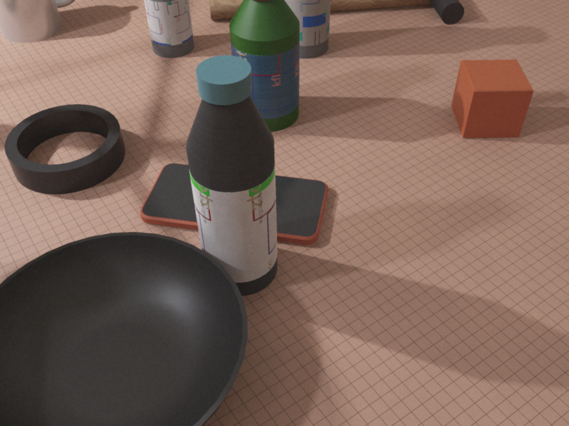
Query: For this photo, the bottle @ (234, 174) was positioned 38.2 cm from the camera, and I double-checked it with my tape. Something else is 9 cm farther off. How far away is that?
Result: 47.2 cm
